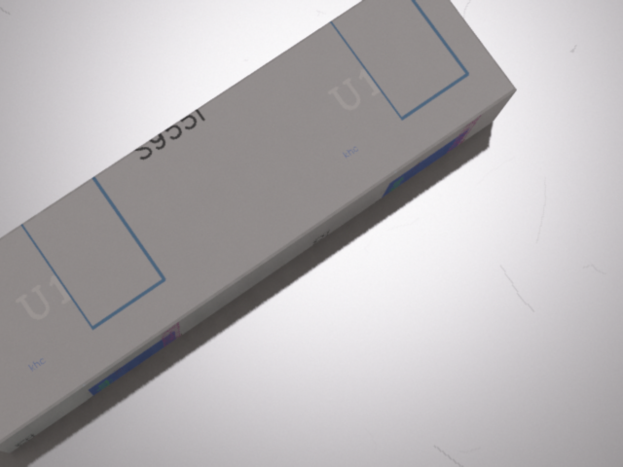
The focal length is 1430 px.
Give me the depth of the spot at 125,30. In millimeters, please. 463 millimeters
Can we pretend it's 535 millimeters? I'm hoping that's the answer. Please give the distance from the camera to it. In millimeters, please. 463 millimeters
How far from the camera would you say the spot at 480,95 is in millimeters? 429 millimeters
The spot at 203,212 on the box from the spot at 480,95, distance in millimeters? 90 millimeters
